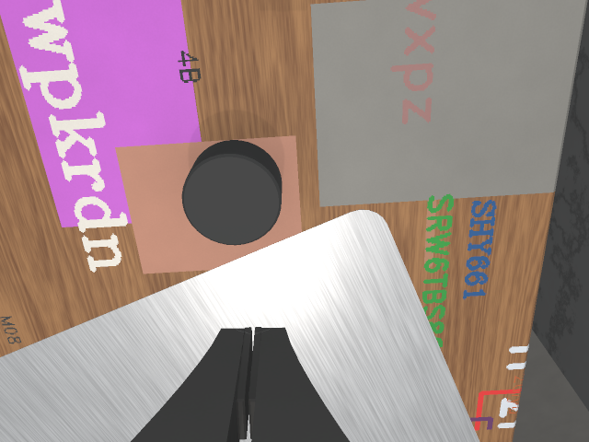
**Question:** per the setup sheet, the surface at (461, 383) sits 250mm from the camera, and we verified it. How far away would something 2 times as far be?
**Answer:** Going by the figure you gave, it's 500mm.

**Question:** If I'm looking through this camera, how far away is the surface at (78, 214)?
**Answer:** 209mm from the camera.

